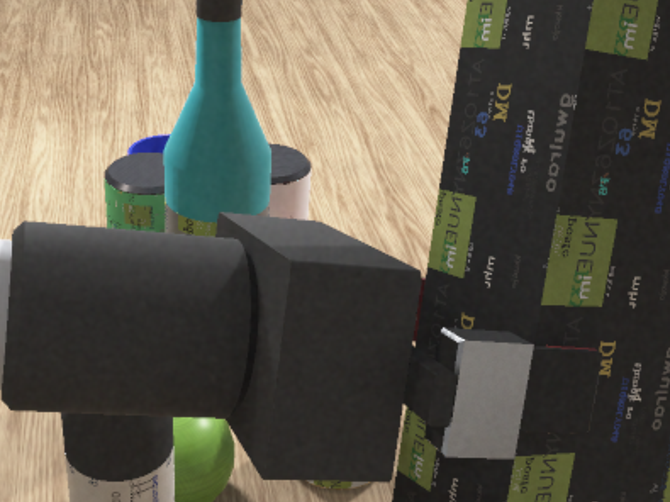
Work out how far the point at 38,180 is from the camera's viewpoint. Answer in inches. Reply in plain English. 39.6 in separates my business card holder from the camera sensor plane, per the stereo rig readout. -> Estimated at 41.6 in.
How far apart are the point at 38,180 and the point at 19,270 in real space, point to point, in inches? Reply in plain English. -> Just about 32.8 in.
